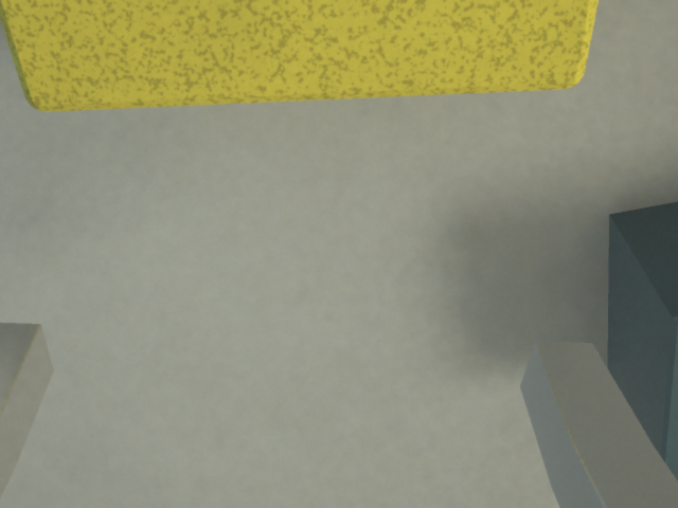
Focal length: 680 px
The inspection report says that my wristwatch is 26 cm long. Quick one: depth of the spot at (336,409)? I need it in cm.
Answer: 20.8 cm from the camera.
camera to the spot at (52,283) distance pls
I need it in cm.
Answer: Approximately 17.8 cm.
